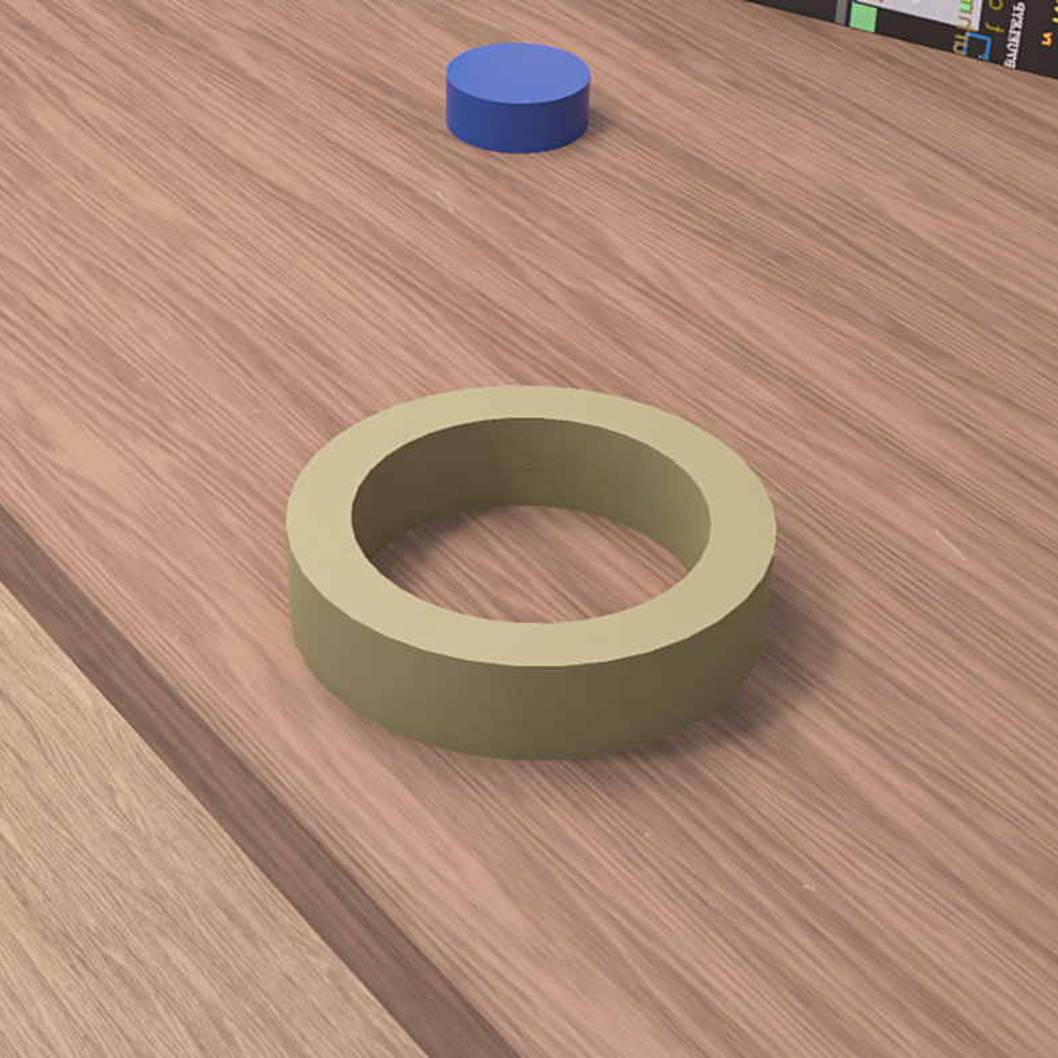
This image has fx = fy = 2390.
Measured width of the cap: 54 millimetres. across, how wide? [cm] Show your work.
Physical span ≈ 5.4 cm (as stated)
Answer: 5.4 cm
